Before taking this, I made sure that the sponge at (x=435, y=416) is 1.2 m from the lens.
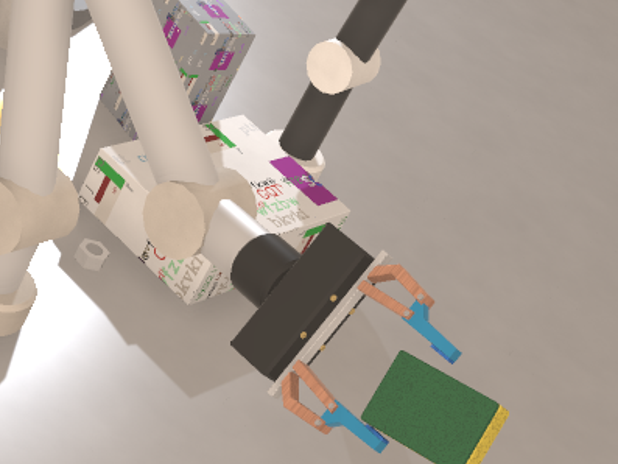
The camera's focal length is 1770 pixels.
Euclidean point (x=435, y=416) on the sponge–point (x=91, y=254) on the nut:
0.47 m
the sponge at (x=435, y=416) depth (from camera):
1.2 m
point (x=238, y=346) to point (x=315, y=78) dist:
0.54 m
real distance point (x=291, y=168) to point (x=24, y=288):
0.39 m
